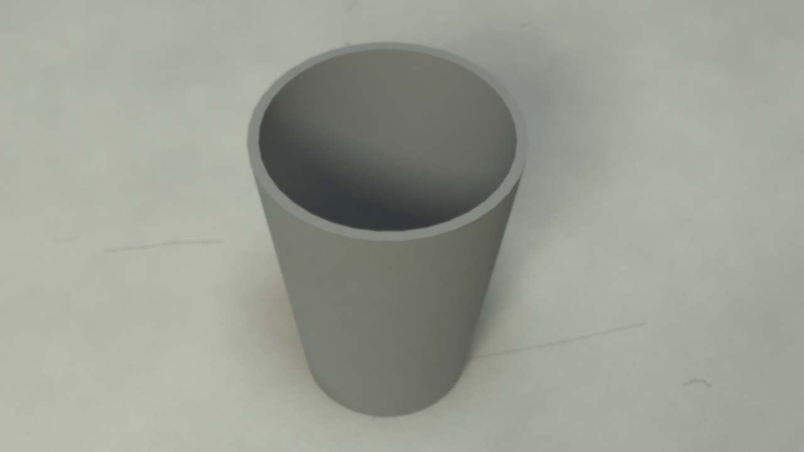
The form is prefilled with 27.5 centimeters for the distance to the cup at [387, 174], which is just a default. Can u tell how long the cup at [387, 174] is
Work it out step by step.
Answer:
Depth ≈ 36.0 cm
Edge pixels: (315, 381), (416, 44)
Apparent span = √((416 − 315)² + (381 − 44)²) = 352 px
Focal length ≈ 1240 px
True span = depth × apparent span / focal length = 36.0 × 352 / 1240 = 10.2 cm
